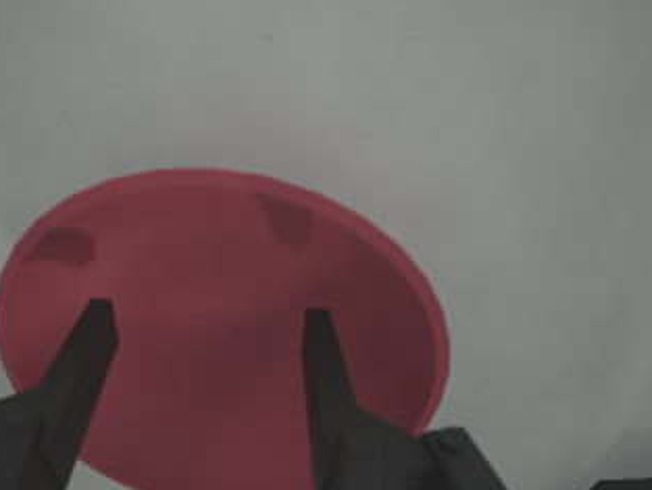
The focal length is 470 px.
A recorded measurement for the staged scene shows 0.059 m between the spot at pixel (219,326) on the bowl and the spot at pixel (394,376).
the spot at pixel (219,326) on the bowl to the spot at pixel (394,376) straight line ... 0.059 m.
